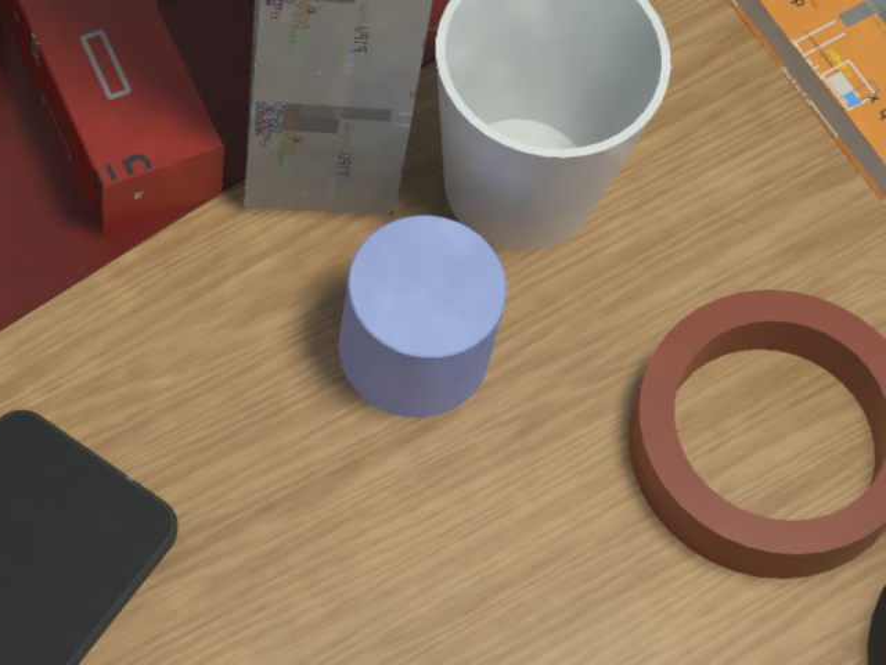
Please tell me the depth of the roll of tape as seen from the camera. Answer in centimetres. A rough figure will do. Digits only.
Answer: 101
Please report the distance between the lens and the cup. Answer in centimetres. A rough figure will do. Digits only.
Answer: 108
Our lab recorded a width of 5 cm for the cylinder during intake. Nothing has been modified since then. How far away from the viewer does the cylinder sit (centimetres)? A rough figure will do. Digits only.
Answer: 95
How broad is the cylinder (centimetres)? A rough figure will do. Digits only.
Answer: 5
